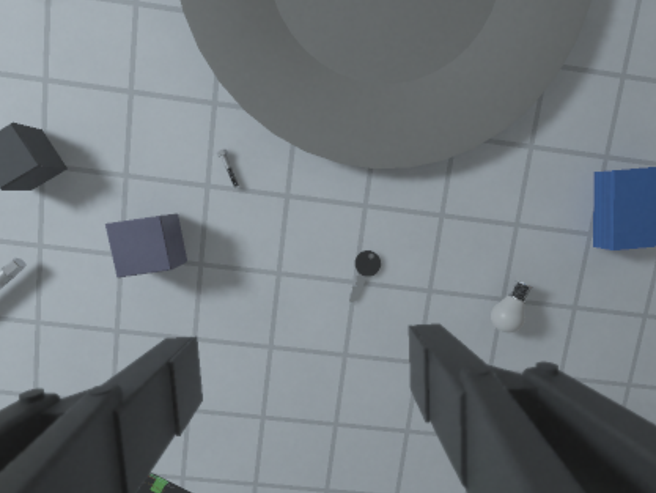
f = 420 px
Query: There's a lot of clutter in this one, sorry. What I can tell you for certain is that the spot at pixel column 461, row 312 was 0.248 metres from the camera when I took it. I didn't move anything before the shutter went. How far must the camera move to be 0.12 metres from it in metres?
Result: 0.128
